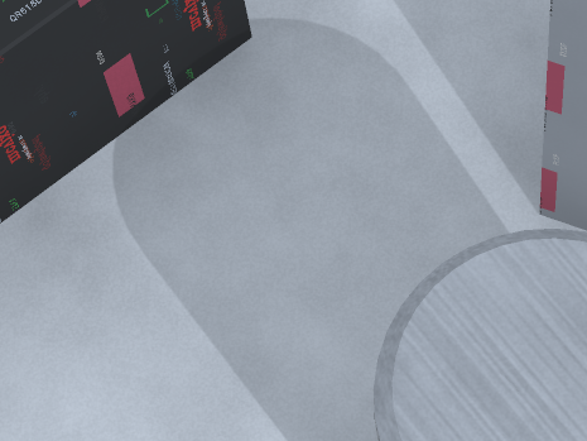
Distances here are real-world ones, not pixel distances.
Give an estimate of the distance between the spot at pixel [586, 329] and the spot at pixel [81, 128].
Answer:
182 mm
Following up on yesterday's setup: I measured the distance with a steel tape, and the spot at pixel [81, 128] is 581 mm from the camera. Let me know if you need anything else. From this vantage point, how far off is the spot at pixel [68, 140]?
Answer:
582 mm
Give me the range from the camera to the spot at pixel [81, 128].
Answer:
581 mm
